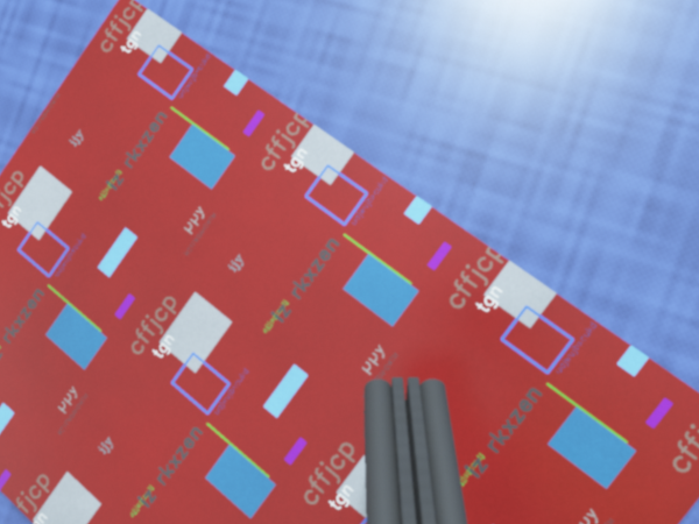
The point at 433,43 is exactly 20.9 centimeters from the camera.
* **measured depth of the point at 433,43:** 20.9 centimeters.
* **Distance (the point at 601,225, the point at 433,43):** 8.2 centimeters.
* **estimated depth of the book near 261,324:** 20 centimeters.
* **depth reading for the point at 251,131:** 20.6 centimeters.
